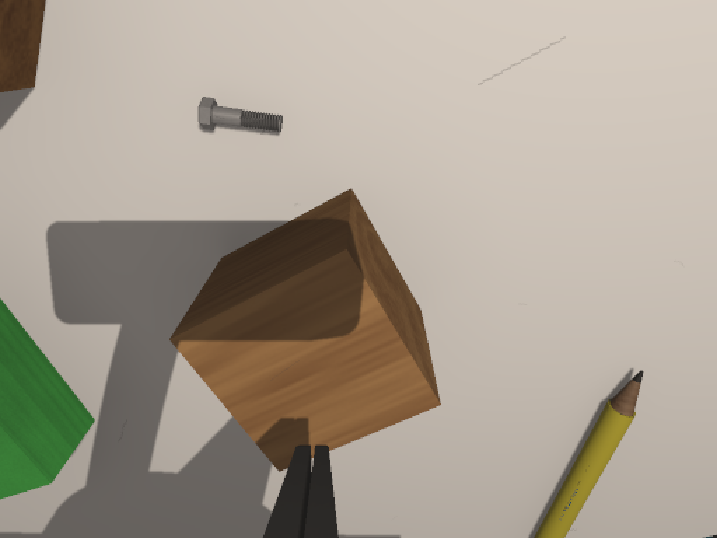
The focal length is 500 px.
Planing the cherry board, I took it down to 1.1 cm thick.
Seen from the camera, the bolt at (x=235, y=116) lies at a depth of 14.2 cm.
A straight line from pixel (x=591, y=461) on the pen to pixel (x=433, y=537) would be 7.9 cm long.
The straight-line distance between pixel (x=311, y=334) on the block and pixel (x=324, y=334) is 0.3 cm.
